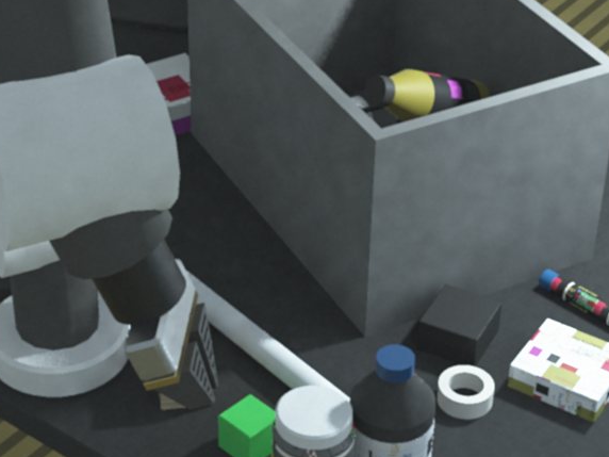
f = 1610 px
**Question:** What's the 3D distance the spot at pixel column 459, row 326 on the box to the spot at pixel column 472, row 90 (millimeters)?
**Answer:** 283 millimeters

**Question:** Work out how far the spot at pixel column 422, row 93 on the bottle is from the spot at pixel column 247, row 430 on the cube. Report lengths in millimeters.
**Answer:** 412 millimeters

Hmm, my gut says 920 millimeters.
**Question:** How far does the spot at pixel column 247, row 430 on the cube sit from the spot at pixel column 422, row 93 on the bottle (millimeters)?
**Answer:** 412 millimeters

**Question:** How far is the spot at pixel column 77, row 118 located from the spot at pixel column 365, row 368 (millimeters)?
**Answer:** 594 millimeters

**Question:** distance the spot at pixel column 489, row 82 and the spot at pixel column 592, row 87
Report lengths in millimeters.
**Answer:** 209 millimeters

